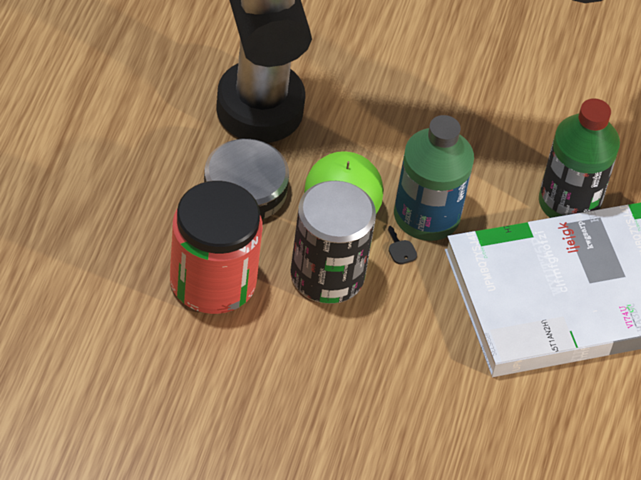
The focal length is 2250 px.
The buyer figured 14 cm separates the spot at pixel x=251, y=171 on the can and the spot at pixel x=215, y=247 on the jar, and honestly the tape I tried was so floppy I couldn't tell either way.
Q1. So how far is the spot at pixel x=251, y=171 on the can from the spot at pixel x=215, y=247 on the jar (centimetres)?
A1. about 17 cm

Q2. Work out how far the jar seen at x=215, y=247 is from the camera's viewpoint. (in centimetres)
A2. about 209 cm

